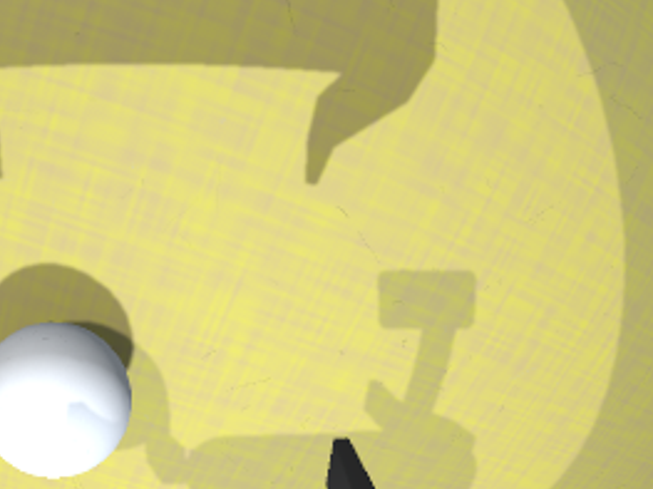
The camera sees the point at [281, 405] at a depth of 29 centimetres.
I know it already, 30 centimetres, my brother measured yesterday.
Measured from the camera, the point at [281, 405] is 30 centimetres away.
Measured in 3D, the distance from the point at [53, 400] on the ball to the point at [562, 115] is 26 centimetres.
